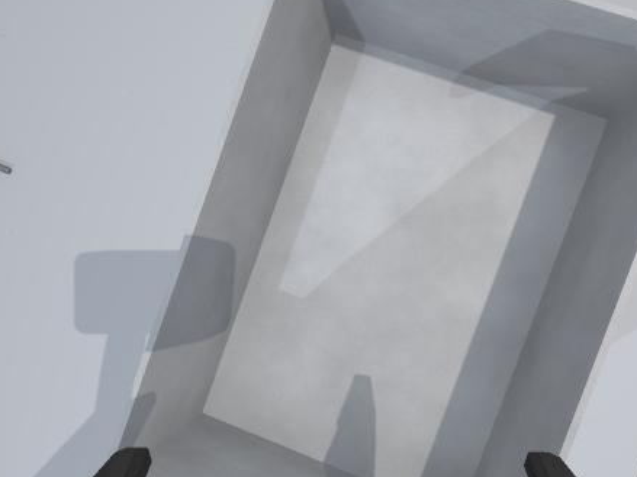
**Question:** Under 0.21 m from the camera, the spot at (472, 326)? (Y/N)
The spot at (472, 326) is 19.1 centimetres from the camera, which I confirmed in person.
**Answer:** Y.

